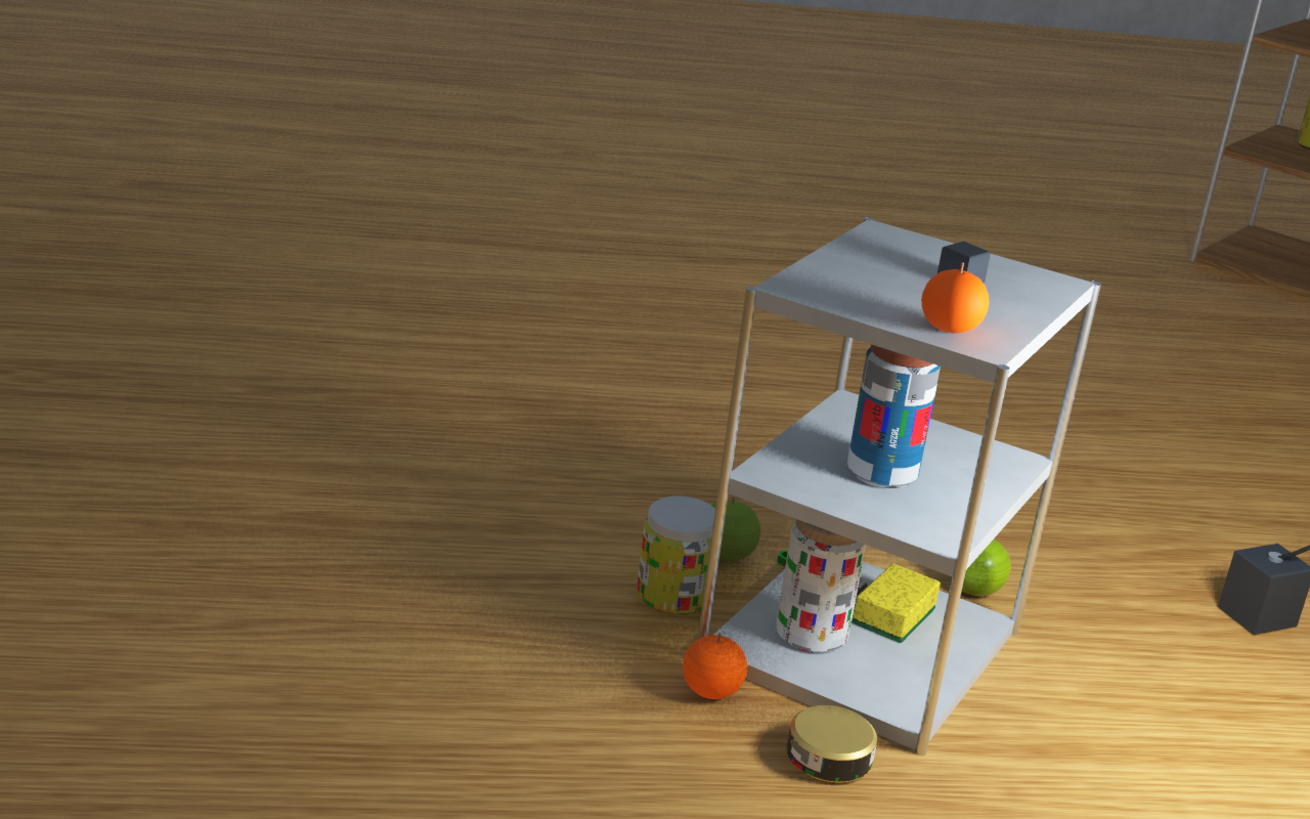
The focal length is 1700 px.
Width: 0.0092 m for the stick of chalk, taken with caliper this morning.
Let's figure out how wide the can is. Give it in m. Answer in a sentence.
The span of the can from edge to edge is 0.08 m.
